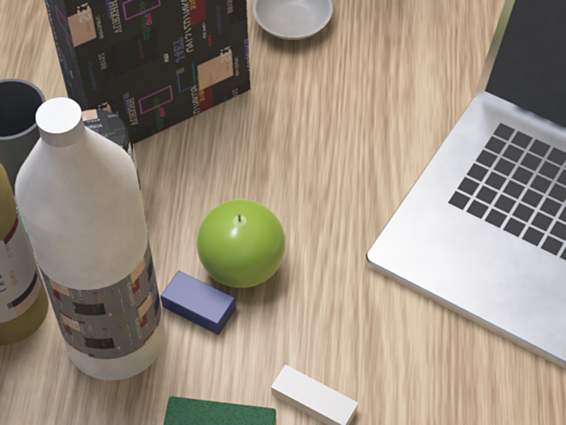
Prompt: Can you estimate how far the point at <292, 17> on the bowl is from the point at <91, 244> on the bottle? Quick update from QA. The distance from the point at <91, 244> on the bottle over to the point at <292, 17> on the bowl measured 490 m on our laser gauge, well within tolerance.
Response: About 490 millimeters, going by the photo. Is 490 m a typo?

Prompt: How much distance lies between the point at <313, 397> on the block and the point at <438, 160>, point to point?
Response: 278 millimeters

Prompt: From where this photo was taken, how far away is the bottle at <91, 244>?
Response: 854 millimeters

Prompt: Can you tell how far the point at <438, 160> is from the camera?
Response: 1146 millimeters

